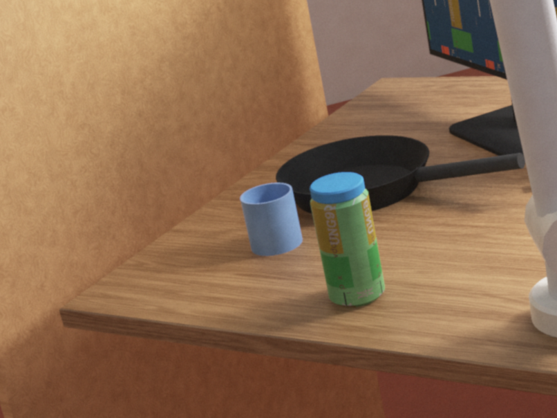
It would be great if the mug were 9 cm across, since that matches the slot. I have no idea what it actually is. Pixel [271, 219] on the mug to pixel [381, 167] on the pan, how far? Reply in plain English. My estimate is 31 cm.
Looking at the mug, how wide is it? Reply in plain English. Close to 7 cm.
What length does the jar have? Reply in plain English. Roughly 16 cm.
